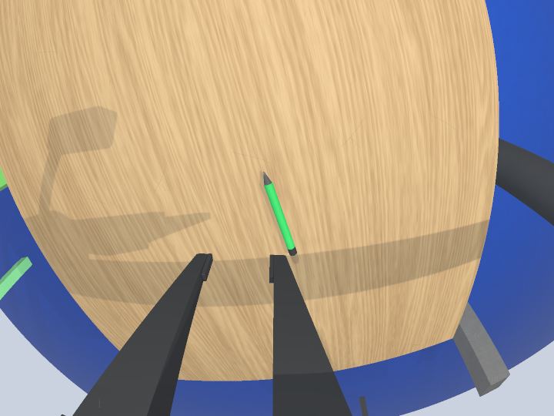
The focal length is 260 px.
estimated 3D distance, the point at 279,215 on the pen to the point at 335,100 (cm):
11
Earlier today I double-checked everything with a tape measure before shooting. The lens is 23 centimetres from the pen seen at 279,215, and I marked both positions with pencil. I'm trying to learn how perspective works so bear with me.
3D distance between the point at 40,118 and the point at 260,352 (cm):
42
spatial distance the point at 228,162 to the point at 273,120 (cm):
5
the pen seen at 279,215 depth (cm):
23
